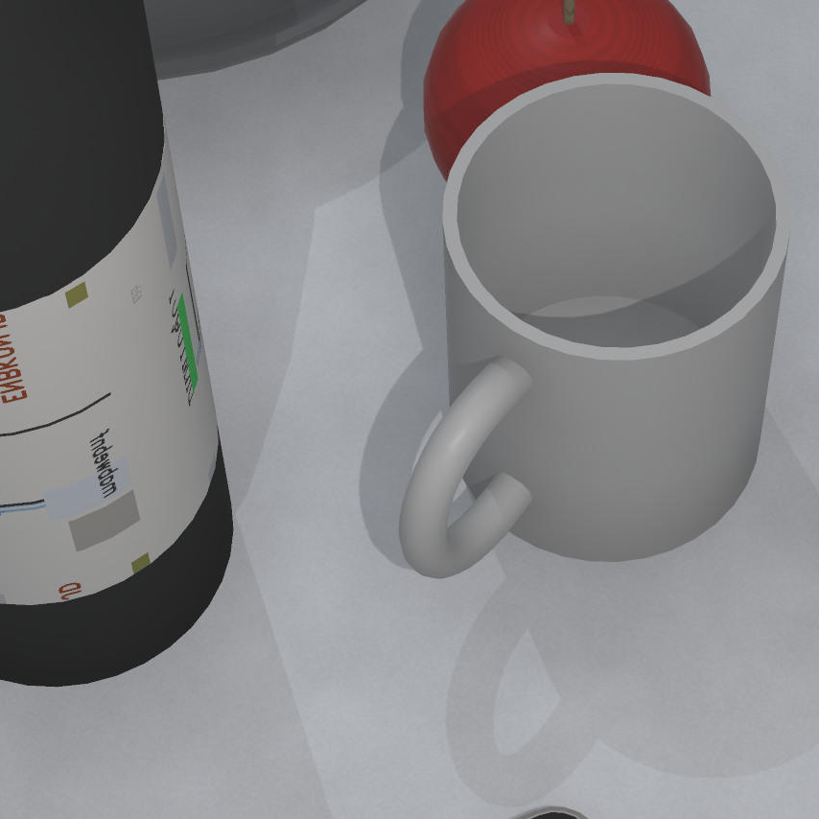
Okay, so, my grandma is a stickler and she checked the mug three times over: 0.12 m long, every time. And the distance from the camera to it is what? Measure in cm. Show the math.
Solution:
Real span = 12.0 cm (from the question)
Opposite edges: (569, 557), (636, 74)
Apparent span = √((636 − 569)² + (557 − 74)²) = 488 px
Focal length ≈ 2900 px
Distance from the camera = focal length × real span ÷ apparent span = 2900 × 12.0 ÷ 488 = 71.3 cm
